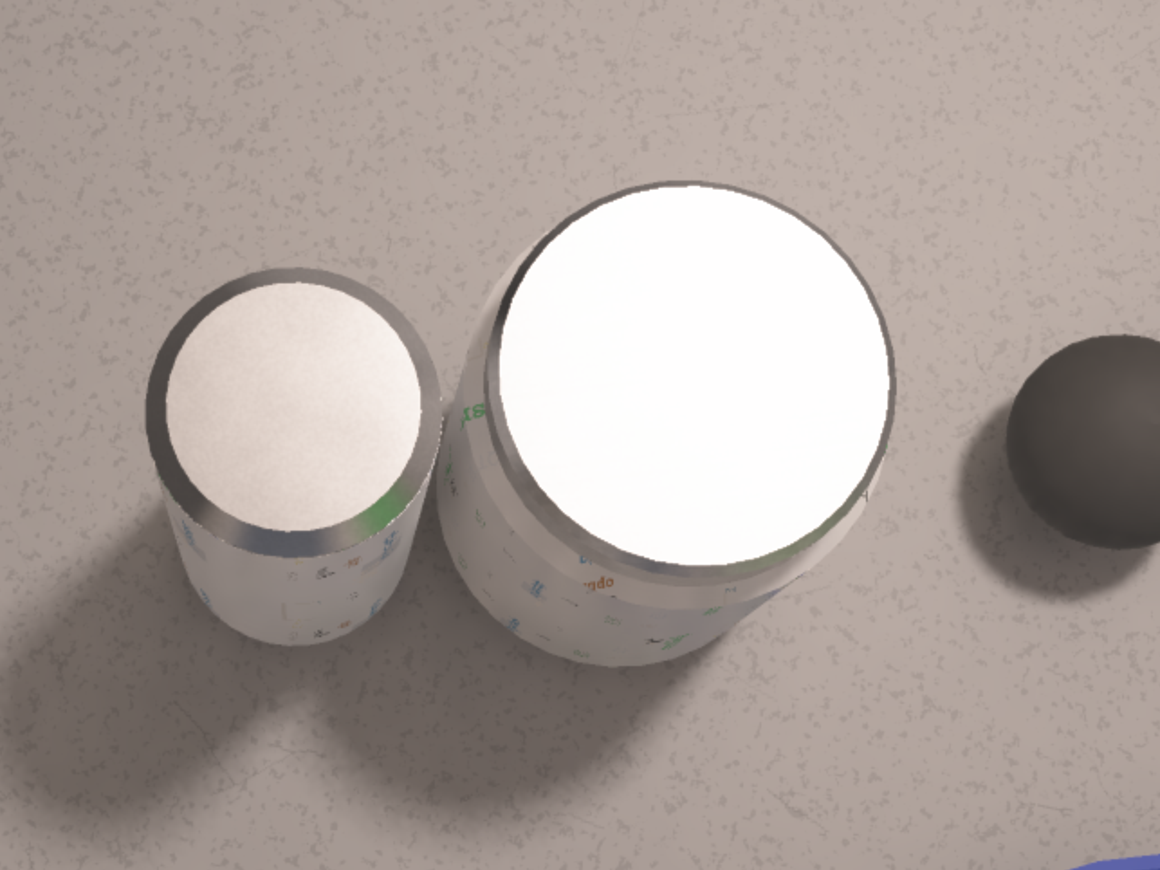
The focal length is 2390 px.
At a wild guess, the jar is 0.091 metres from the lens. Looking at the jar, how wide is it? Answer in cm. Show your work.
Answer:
Distance from the camera ≈ 44.5 cm
Edge pixels: (462, 368), (873, 486)
Size in pixels = √((873 − 462)² + (486 − 368)²) = 428 px
True size = distance from the camera × size in pixels / focal length = 44.5 × 428 / 2390 = 8.0 cm
